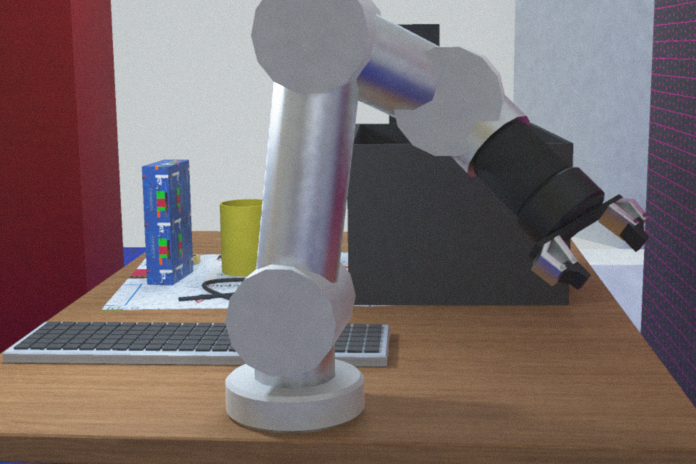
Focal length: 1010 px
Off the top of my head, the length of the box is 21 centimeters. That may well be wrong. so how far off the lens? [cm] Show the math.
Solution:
True span ≈ 18.8 cm
Opposite edges: (165, 159), (170, 285)
Span in the image = √((170 − 165)² + (285 − 159)²) = 126 px
Depth = focal length × true span / span in the image = 1010 × 18.8 / 126 = 150.7 cm
